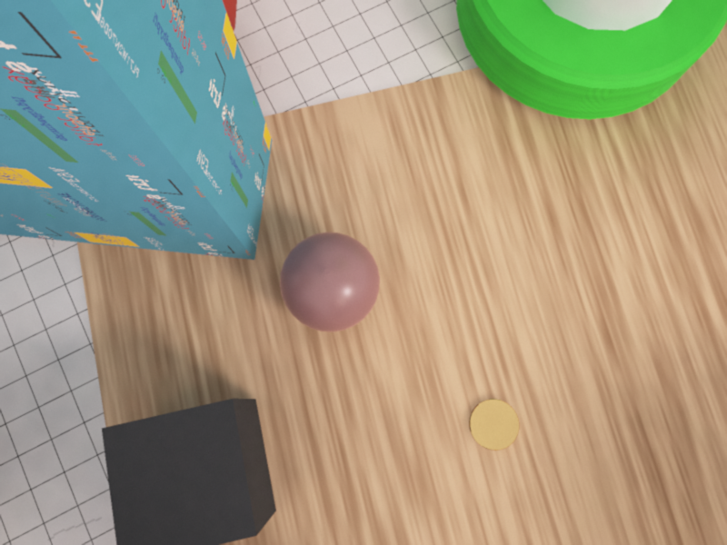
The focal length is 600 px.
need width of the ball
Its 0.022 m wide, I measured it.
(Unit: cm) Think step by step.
Physical size ≈ 2.2 cm (your figure)
So the width is 2.2 cm.
